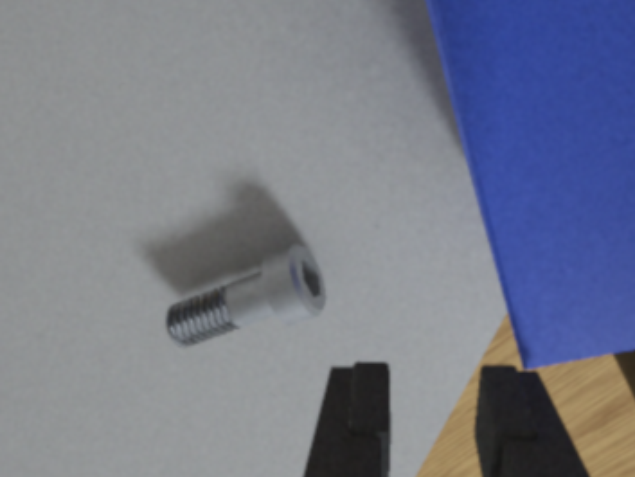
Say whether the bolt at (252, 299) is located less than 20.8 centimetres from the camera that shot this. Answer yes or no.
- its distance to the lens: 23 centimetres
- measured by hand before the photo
No
